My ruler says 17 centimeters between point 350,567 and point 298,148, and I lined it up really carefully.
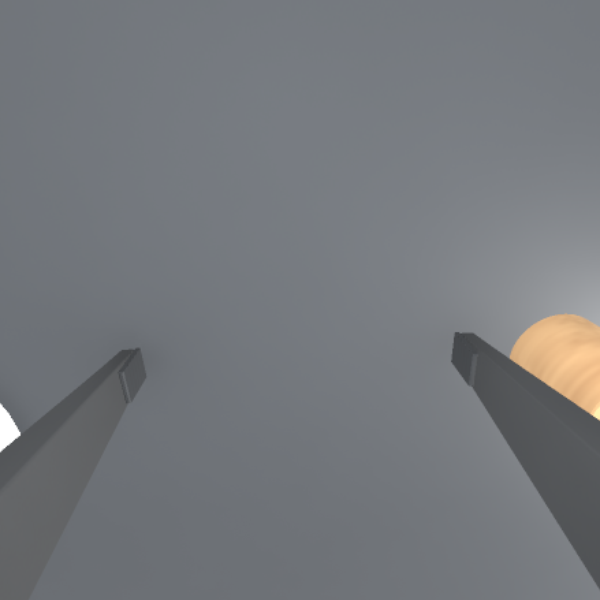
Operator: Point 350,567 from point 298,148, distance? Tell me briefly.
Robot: I get 17 centimeters.
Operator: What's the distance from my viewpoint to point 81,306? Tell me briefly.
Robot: 12.2 centimeters from the camera.
